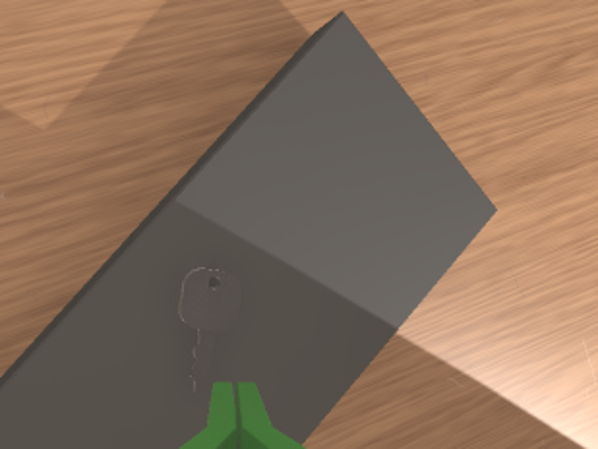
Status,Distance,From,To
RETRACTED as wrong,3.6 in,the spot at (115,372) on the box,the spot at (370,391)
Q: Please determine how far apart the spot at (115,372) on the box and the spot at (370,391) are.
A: 4.3 in
